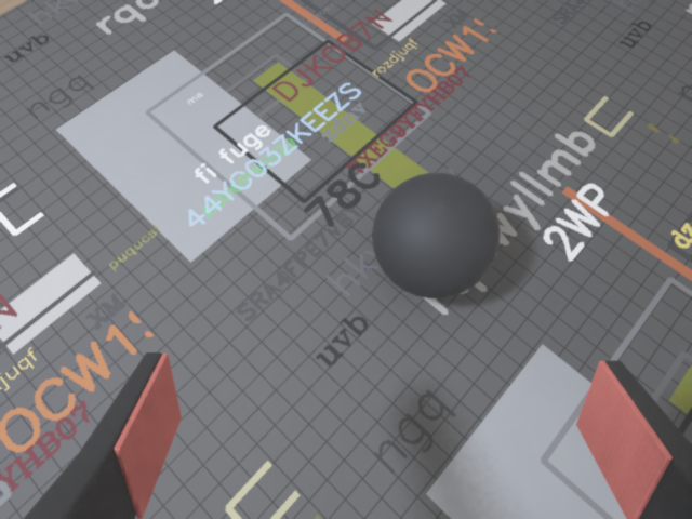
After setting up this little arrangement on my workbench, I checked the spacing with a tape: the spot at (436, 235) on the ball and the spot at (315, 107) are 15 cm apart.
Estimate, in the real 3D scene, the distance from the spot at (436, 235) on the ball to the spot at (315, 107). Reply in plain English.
It comes to 15 cm.

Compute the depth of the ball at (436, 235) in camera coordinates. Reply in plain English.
20.3 cm from the camera.

